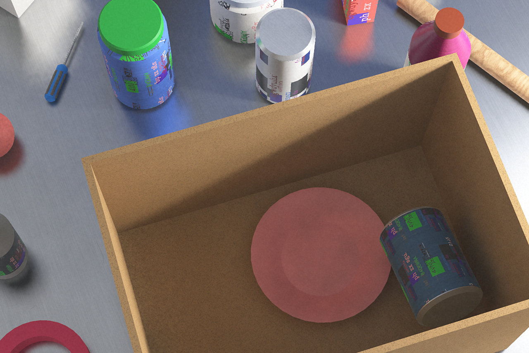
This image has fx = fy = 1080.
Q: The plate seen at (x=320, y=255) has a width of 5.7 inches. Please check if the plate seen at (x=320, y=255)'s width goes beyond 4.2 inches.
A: Yes.
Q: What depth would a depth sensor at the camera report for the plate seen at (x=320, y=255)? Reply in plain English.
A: The camera sees the plate seen at (x=320, y=255) at a depth of 47.5 inches.
